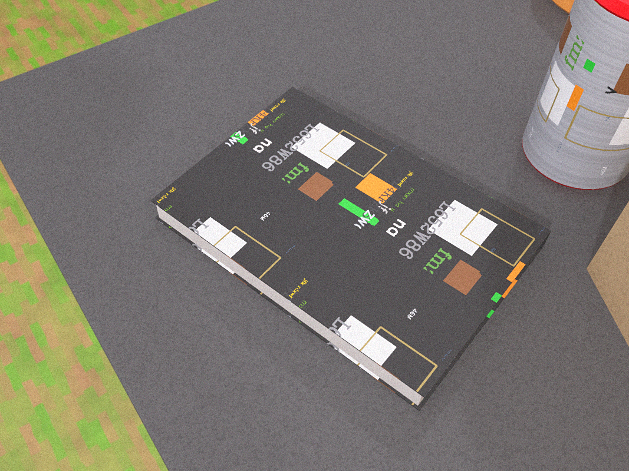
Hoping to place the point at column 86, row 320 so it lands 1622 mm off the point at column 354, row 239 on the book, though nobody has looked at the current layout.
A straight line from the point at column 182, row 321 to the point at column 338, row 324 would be 83 mm long.
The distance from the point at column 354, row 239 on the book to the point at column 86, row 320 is 1127 mm.
